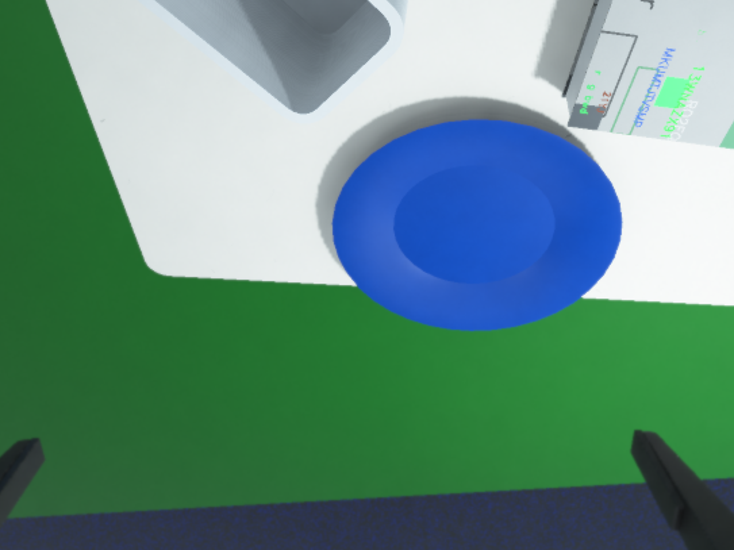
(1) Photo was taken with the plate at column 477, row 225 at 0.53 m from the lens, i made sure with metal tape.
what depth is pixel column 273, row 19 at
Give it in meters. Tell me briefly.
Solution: The camera is 0.396 m from pixel column 273, row 19.
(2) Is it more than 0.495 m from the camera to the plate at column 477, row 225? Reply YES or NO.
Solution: YES
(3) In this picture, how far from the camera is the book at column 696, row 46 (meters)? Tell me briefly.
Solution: The camera is 0.377 m from the book at column 696, row 46.
